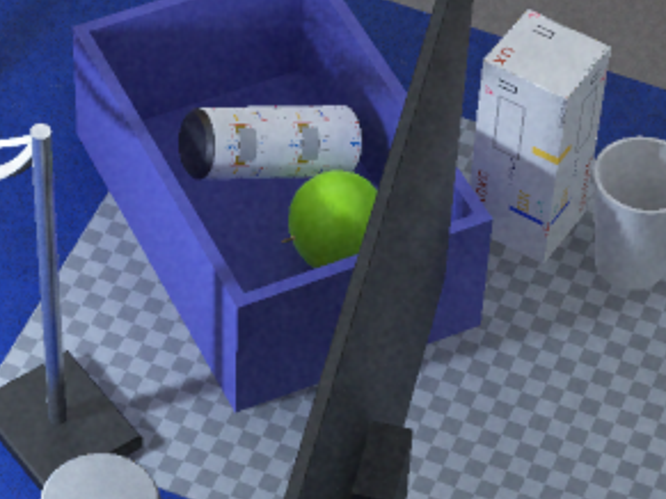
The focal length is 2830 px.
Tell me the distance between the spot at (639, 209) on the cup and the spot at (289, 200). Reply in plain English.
Measured in 3D, the distance from the spot at (639, 209) on the cup to the spot at (289, 200) is 0.27 meters.
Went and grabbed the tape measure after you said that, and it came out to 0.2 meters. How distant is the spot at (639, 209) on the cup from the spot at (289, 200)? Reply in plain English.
The straight-line distance between the spot at (639, 209) on the cup and the spot at (289, 200) is 0.2 meters.
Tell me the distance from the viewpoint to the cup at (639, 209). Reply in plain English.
Seen from the camera, the cup at (639, 209) lies at a depth of 1.61 meters.
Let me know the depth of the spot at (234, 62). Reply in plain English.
The z-distance from the camera to the spot at (234, 62) is 1.68 meters.
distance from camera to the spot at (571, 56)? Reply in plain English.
The spot at (571, 56) has a depth from the camera of 1.53 meters.
